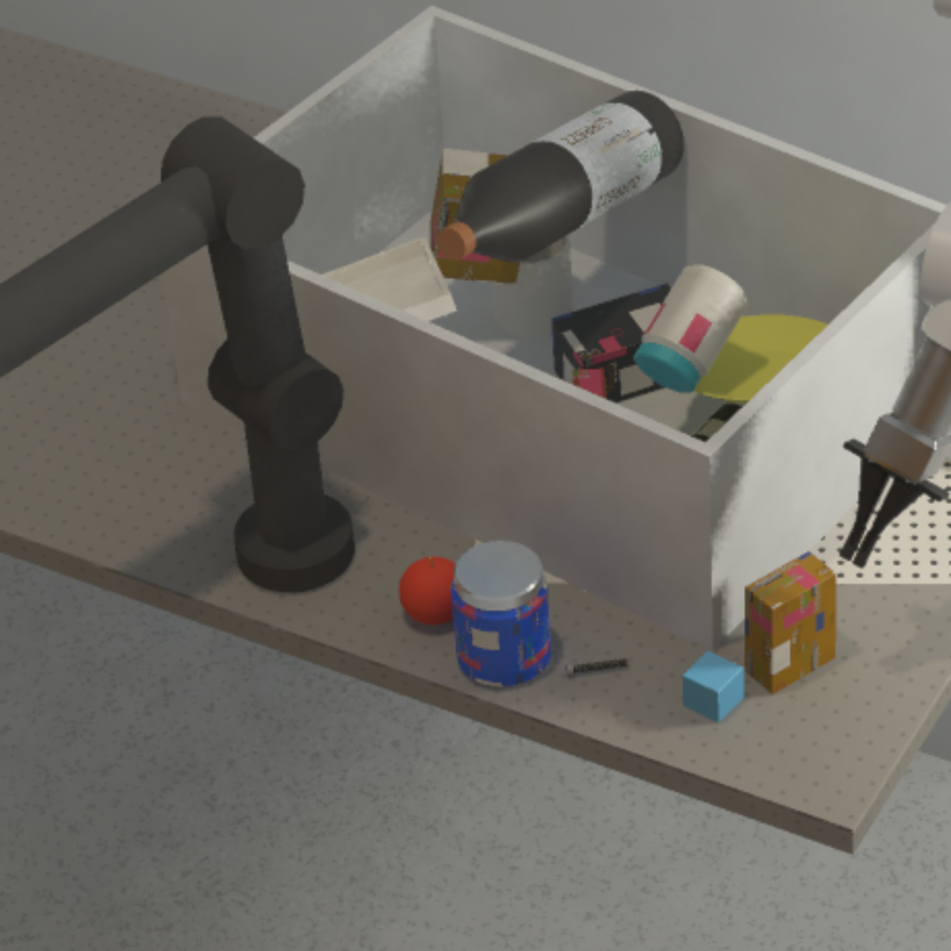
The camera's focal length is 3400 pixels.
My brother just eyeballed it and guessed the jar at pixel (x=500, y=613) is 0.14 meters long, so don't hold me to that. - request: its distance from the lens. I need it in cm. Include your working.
True size: about 12.2 cm
Edge pixels: (496, 541), (505, 685)
Size in pixels = sqrt((505 - 496)^2 + (685 - 541)^2) = 144 px
Distance = focal length * true size / size in pixels = 3400 * 12.2 / 144 = 288.1 cm
